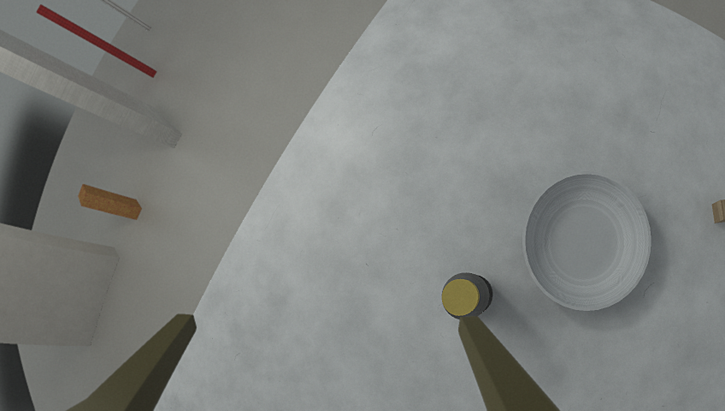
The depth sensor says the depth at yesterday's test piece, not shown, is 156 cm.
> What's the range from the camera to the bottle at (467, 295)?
Approx. 26.9 cm.
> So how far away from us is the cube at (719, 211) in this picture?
Approx. 24.1 cm.
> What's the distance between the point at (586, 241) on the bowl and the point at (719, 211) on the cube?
Approx. 16.8 cm.
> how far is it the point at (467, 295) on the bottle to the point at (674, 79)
Approx. 37.8 cm.
